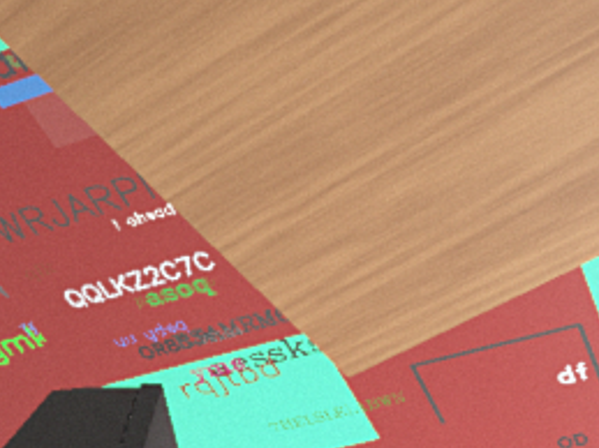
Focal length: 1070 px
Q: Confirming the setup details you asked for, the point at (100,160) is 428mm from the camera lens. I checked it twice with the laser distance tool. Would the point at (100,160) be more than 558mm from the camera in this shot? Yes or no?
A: No.
